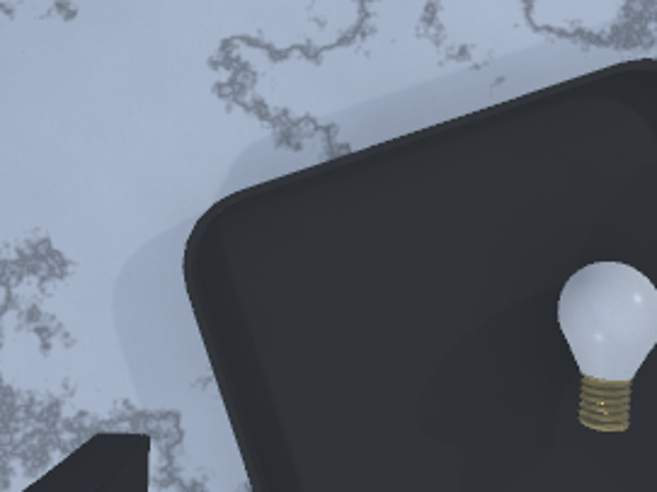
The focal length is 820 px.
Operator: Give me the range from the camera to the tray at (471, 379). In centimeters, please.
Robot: 21.4 centimetres
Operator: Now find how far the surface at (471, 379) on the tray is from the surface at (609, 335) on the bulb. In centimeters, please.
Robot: 4 centimetres
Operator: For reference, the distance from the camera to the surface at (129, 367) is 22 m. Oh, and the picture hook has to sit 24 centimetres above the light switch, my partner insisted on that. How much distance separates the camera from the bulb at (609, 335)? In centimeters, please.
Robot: 18.8 centimetres
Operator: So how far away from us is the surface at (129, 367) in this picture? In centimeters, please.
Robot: Roughly 22.1 centimetres. The 22 m figure must have the wrong number or unit.
